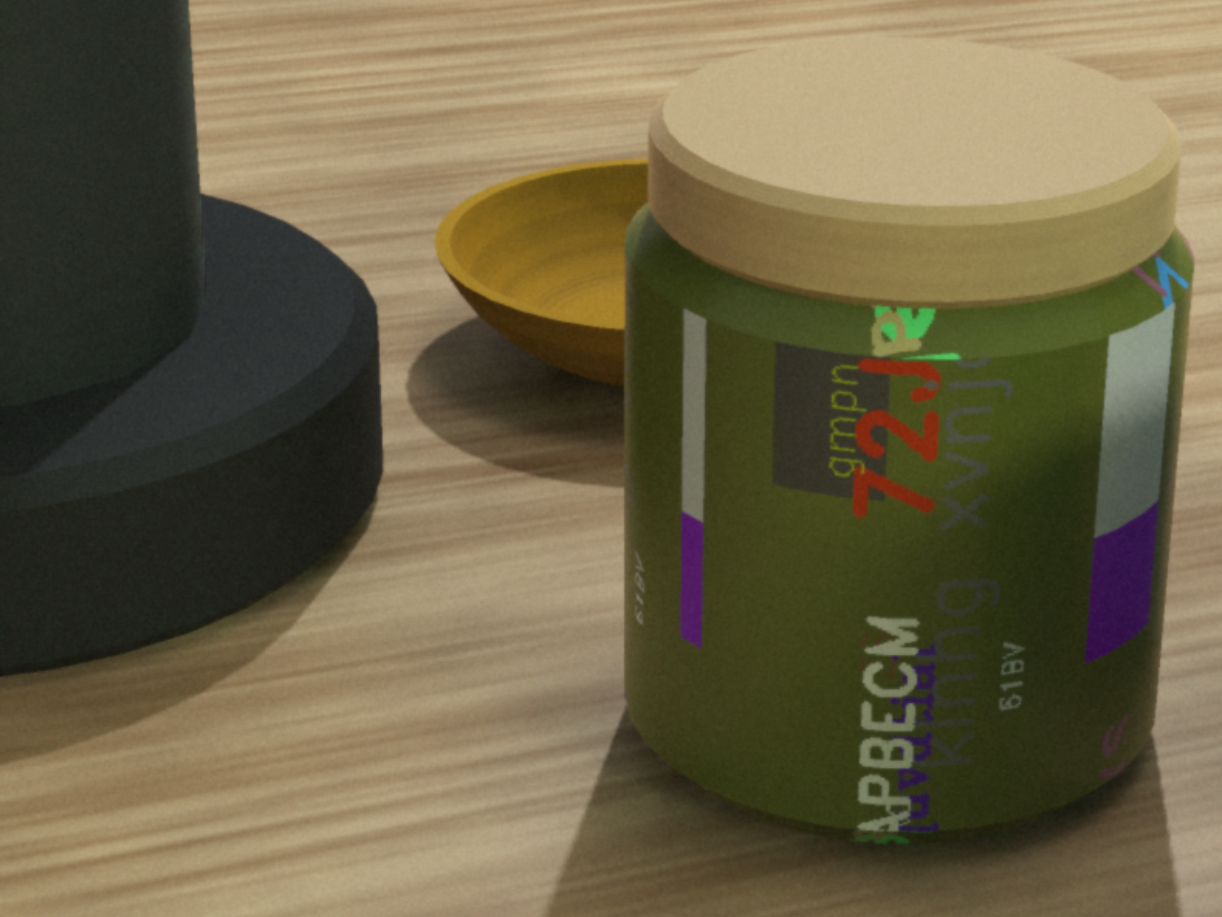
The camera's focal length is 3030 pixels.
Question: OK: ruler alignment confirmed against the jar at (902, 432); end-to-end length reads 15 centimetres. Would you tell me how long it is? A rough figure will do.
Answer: 15 centimetres

